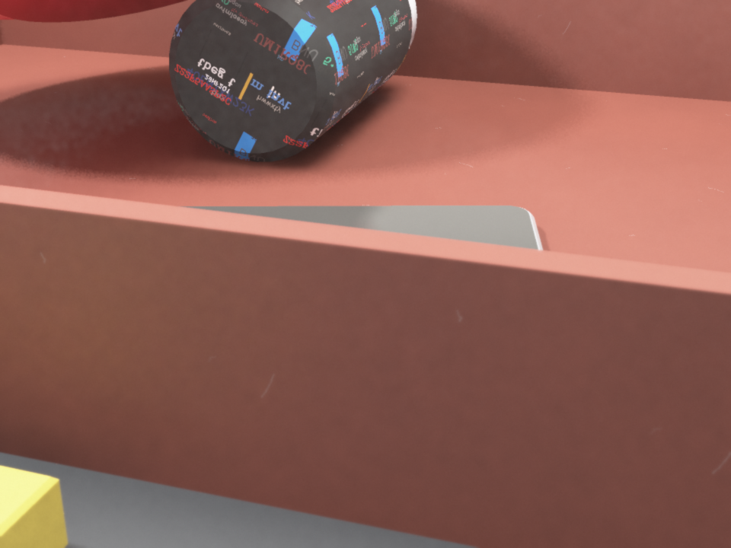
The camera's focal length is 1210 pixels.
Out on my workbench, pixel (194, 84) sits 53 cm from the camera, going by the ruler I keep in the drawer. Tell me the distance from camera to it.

53 cm, going by the figure you gave.

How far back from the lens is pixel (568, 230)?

46.5 cm from the camera.

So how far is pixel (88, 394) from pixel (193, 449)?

I get 3.1 cm.

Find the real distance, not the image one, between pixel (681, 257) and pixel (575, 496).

Straight line: 18.5 cm.

